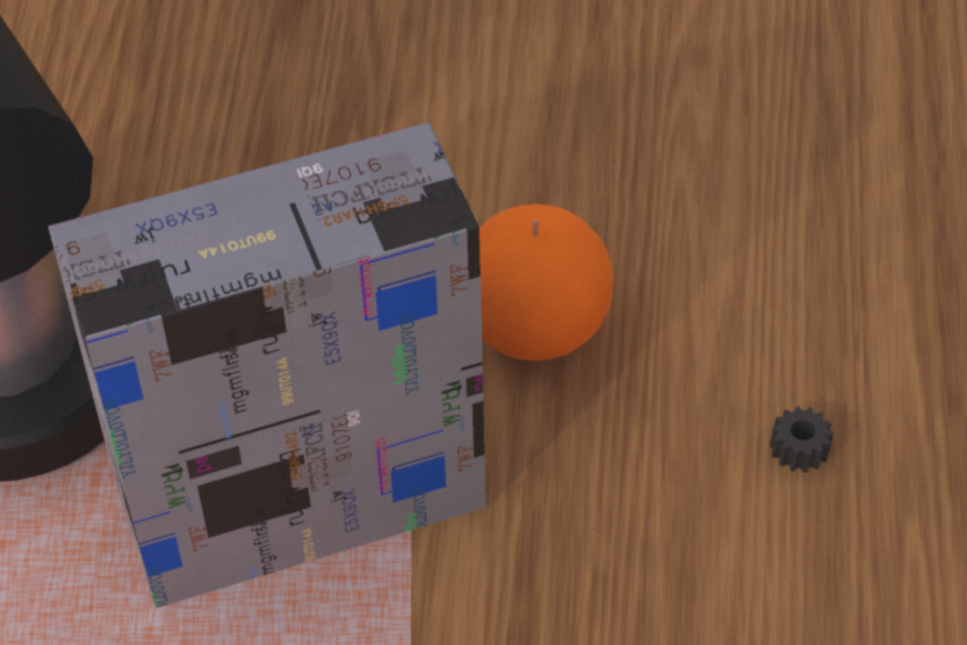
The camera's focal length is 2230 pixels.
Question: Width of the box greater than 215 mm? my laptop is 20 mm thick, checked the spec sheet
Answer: No

